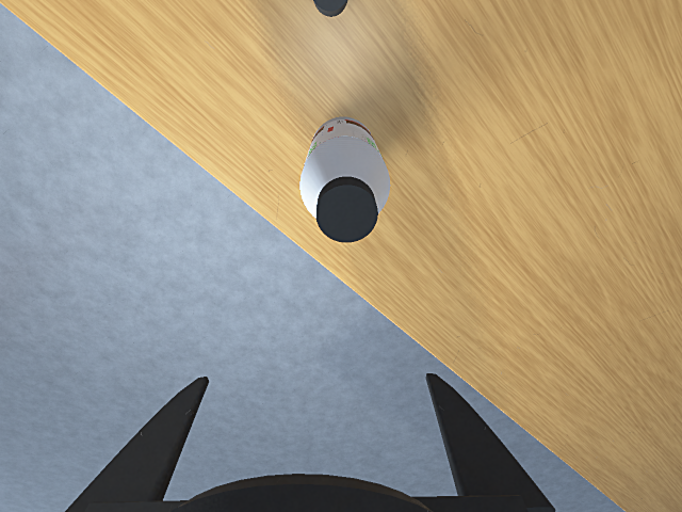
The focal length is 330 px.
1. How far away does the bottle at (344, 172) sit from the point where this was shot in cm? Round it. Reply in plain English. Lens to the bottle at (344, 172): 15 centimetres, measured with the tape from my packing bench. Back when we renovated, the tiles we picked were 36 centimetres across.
15 centimetres.
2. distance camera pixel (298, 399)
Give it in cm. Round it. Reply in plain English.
The camera is 154 centimetres from pixel (298, 399).
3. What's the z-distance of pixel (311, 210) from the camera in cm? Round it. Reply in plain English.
17 centimetres from the camera.
